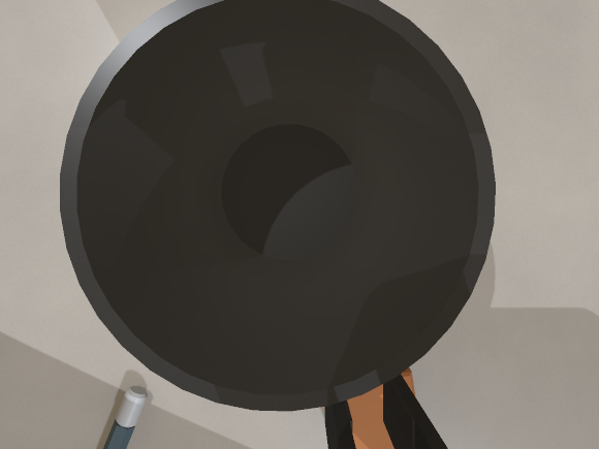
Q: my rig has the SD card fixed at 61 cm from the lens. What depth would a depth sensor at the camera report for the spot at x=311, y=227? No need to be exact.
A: 18 cm.
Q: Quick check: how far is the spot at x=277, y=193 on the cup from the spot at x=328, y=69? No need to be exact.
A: 7 cm.
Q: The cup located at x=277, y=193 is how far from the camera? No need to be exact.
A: 18 cm.
